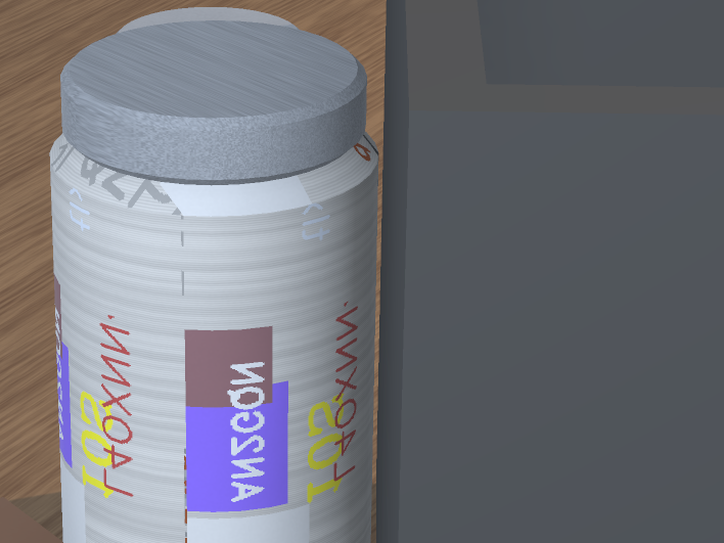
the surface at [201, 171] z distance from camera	0.557m
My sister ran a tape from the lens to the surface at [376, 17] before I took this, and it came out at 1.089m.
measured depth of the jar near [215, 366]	0.572m
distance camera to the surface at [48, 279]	0.848m
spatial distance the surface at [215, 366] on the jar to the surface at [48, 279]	0.285m
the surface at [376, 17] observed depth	1.089m
